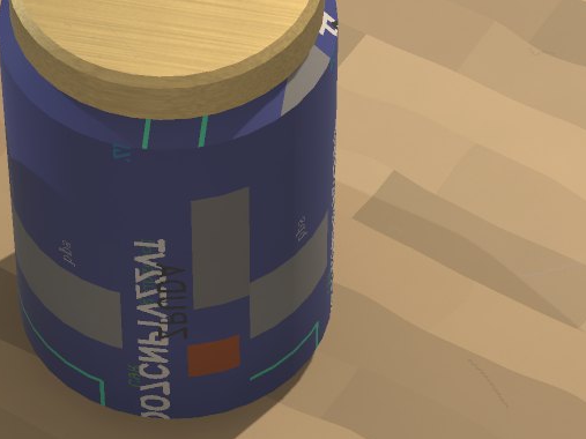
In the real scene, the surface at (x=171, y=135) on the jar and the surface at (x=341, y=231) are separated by 0.138 meters, point to point.
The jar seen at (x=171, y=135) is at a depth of 0.902 meters.
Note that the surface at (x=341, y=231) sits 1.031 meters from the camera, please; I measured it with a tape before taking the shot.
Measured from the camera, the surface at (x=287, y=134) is 0.916 meters away.
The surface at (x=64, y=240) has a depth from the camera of 0.942 meters.
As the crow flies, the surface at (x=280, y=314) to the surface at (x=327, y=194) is 0.033 meters.
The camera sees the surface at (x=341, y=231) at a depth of 1.031 meters.
